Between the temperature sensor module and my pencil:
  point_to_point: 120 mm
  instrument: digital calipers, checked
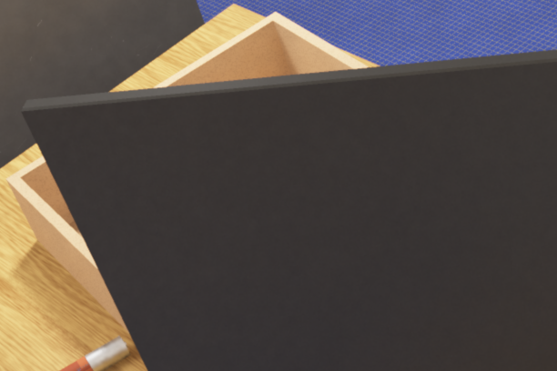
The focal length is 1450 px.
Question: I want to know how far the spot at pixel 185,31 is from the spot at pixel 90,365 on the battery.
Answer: 588 mm

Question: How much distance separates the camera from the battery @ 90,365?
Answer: 1166 mm

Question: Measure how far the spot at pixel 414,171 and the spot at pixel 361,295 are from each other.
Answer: 87 mm

